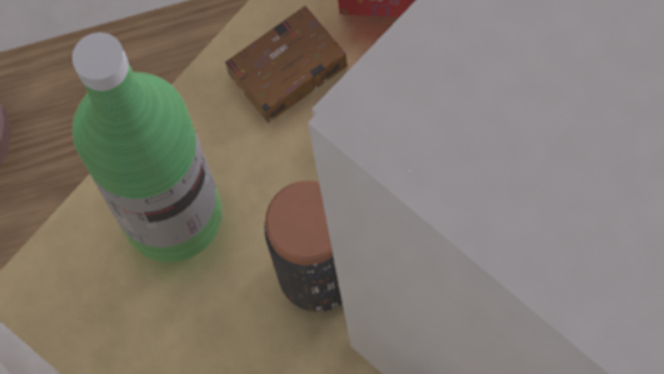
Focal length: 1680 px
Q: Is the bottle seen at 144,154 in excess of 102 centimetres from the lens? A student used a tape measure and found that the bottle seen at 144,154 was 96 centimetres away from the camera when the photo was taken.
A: no
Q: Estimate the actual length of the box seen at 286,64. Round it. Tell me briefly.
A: 7 centimetres end to end.
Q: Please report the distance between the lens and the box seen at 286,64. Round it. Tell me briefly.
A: 115 centimetres from the camera.
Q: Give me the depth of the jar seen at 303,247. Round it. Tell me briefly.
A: 100 centimetres from the camera.
